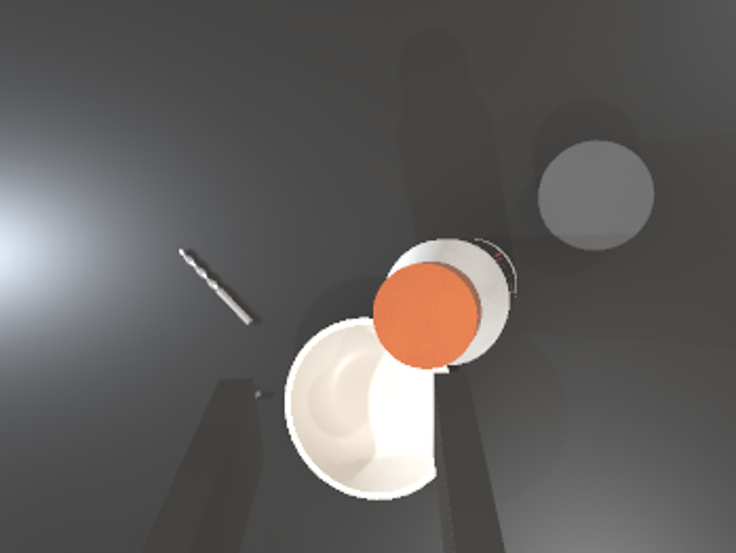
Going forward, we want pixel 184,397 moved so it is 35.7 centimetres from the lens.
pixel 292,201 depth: 29.5 centimetres
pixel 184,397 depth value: 32.1 centimetres
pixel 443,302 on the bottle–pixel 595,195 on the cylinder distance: 10.6 centimetres
